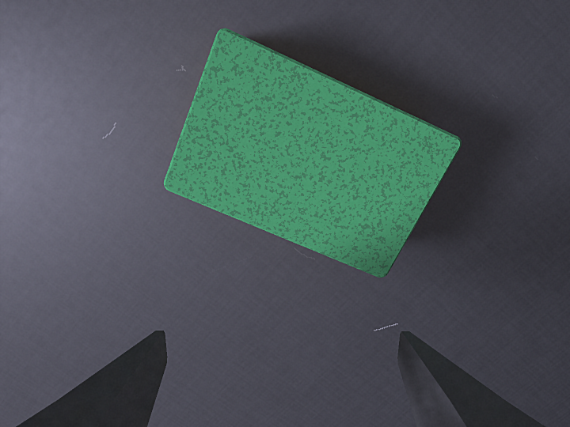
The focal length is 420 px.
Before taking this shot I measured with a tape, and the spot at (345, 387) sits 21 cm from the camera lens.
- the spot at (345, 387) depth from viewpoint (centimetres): 21
